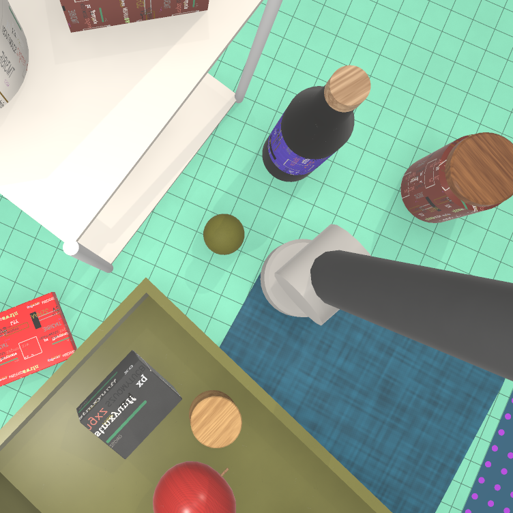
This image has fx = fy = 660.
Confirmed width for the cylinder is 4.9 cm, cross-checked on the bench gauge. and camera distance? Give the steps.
Physical span ≈ 4.9 cm (given)
Edge pixels: (192, 430), (237, 408)
Span in pixels = √((237 − 192)² + (430 − 408)²) = 50 px
Distance = focal length × physical span / span in pixels = 660 × 4.9 / 50 = 64.7 cm
